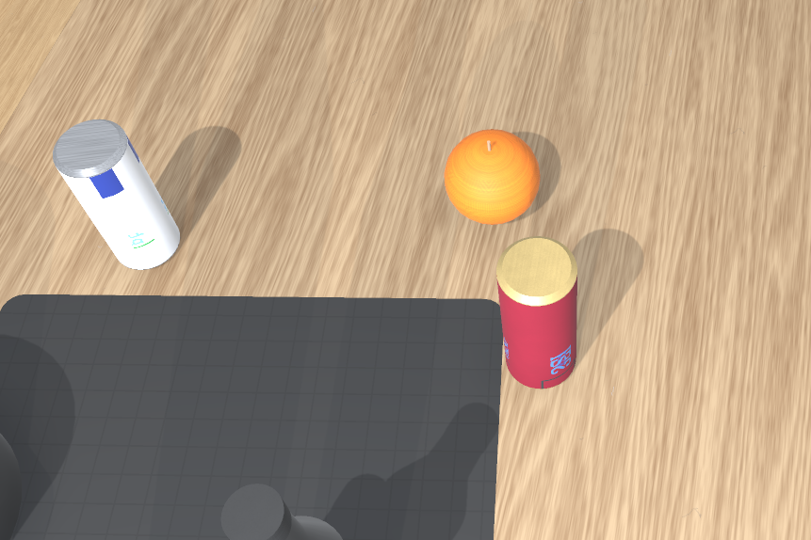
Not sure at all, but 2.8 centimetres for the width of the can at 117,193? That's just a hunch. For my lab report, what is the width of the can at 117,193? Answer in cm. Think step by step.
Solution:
Distance ≈ 78.7 cm
Edge pixels: (87, 214), (148, 174)
Apparent size = √((148 − 87)² + (214 − 174)²) = 73 px
Focal length ≈ 1060 px
Real size = distance × apparent size / focal length = 78.7 × 73 / 1060 = 5.4 cm
